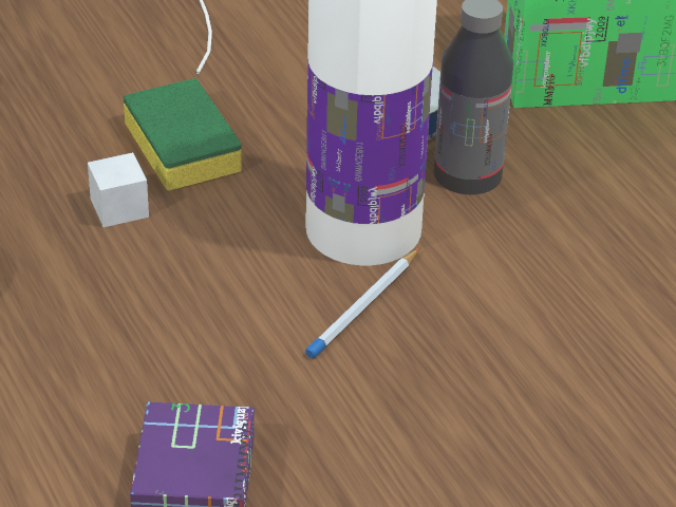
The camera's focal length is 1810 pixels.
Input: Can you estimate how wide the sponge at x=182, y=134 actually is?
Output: 0.07 meters
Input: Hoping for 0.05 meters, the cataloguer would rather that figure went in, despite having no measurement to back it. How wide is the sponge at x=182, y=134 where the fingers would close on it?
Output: 0.07 meters, roughly.
